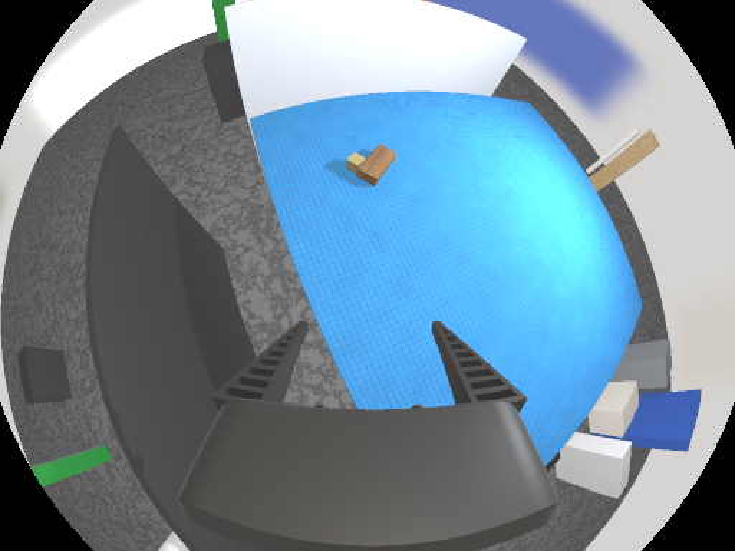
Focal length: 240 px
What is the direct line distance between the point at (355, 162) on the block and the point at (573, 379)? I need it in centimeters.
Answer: 76.6 cm
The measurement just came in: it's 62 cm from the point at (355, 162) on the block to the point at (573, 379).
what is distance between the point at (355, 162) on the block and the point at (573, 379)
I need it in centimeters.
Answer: 62 cm
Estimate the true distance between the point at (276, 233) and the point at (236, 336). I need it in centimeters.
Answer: 43.1 cm
